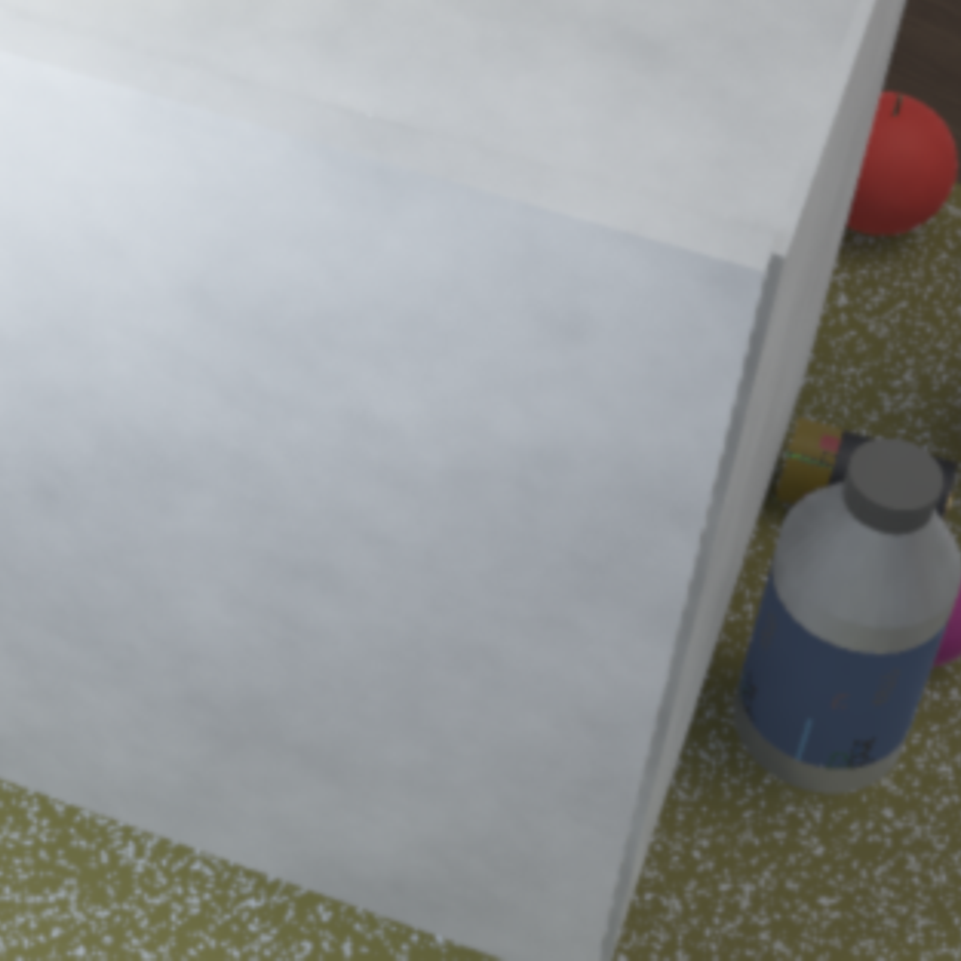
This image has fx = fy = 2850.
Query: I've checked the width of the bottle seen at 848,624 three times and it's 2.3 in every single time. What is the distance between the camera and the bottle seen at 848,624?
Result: Depth: 36.9 in.
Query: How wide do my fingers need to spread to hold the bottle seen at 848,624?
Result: It's 2.3 in, as stated.
